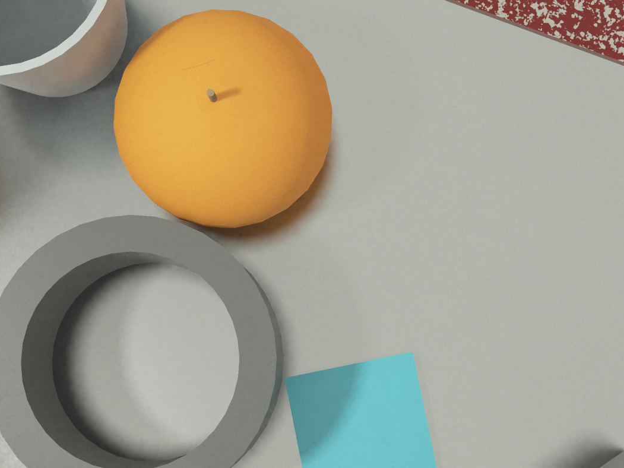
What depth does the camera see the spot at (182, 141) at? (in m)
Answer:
0.445
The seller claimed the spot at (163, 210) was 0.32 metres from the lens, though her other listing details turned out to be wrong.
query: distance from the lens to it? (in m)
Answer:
0.514
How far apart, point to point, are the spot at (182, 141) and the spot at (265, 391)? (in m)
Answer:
0.091
